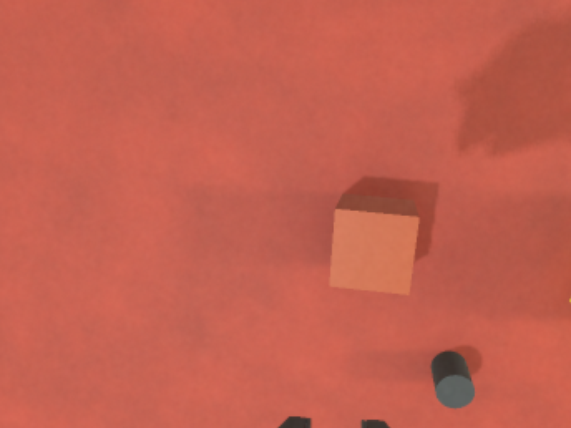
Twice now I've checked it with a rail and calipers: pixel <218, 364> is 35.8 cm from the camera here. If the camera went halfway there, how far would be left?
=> That would be 17.9 cm.
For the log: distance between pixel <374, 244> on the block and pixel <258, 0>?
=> 17.2 cm
